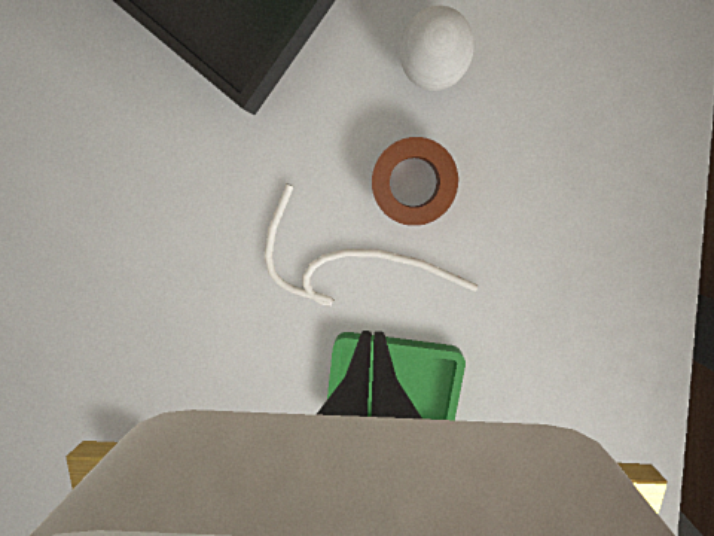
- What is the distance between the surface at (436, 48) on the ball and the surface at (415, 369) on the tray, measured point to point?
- around 212 millimeters
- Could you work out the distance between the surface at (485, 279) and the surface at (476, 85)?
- around 130 millimeters
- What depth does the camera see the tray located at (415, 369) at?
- around 282 millimeters
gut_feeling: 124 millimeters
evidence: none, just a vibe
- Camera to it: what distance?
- around 282 millimeters
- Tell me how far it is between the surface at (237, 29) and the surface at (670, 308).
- around 352 millimeters
